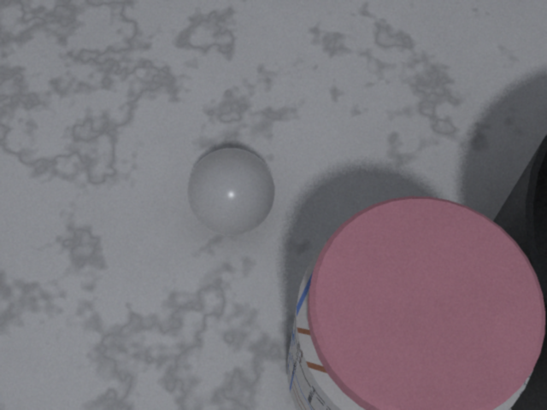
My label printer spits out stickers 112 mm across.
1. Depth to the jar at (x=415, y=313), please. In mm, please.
Roughly 270 mm
